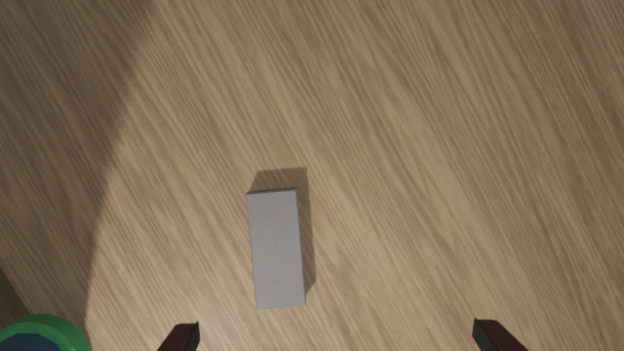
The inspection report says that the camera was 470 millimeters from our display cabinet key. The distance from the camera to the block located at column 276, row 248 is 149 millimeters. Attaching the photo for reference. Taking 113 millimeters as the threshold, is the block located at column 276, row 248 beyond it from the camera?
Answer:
Yep.
